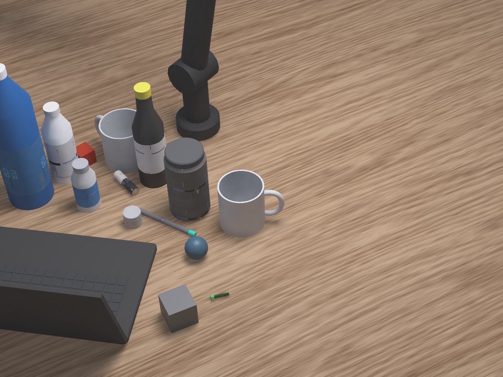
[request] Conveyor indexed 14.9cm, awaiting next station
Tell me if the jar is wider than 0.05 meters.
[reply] yes
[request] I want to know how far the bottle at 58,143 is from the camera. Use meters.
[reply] 1.78
